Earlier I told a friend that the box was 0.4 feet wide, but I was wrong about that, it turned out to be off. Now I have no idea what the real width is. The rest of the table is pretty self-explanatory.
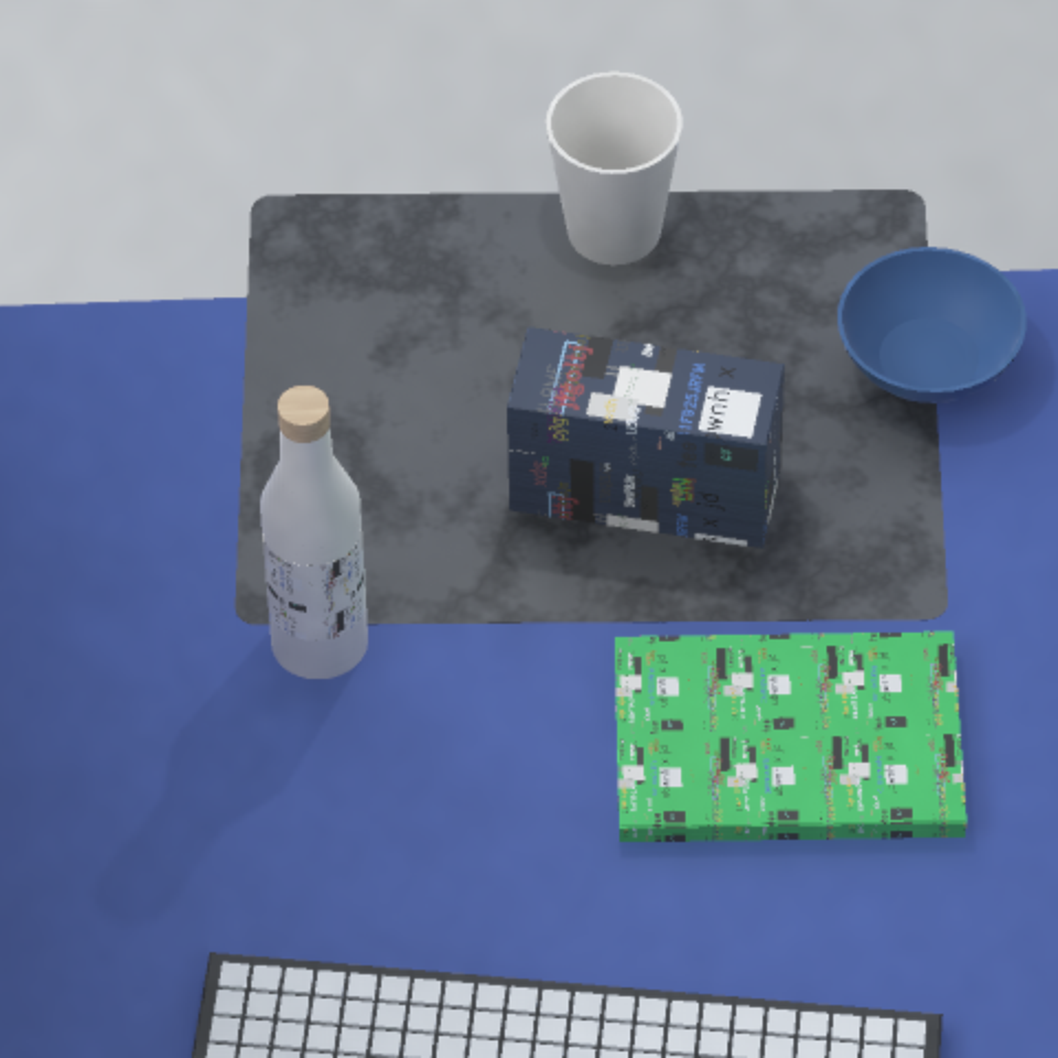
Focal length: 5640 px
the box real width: 0.6 feet
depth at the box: 11.4 feet
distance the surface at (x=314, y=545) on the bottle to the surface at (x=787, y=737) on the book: 1 foot
